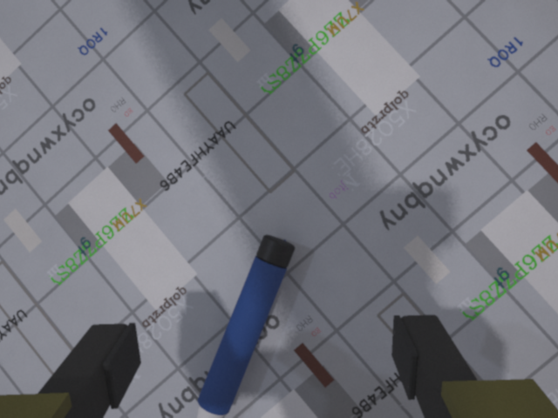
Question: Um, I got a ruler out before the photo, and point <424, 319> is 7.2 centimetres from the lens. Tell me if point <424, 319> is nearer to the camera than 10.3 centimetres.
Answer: Yes.

